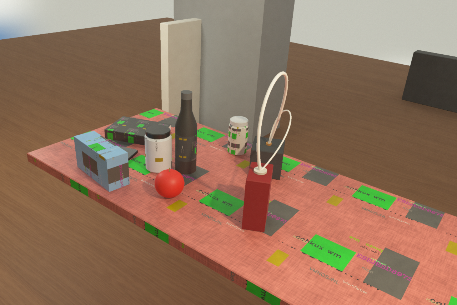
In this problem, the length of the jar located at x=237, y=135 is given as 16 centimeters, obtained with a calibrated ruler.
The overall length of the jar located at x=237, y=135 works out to 16 centimeters.
